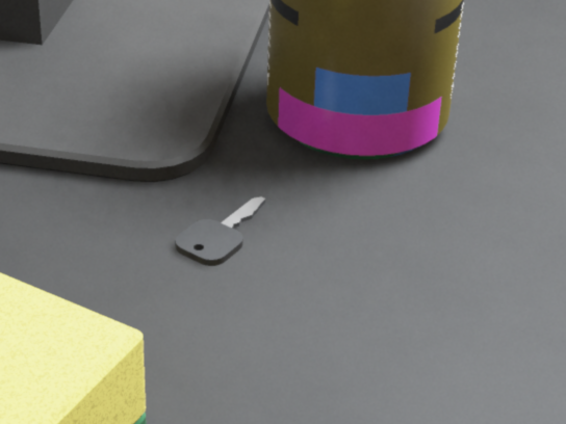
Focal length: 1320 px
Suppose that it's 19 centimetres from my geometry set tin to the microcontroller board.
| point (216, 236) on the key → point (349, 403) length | 9.6 centimetres |
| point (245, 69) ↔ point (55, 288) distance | 16.6 centimetres |
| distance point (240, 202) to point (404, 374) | 11.2 centimetres |
